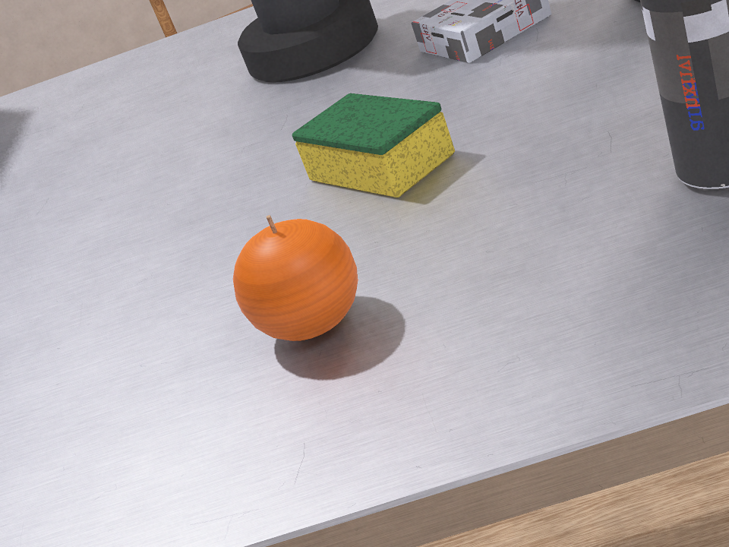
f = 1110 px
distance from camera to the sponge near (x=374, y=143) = 70.1 centimeters.
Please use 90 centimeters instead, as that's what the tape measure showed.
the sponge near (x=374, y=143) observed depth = 90 centimeters.
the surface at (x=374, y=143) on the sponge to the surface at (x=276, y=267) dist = 20.4 centimeters.
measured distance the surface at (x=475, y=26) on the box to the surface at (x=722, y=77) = 41.6 centimeters.
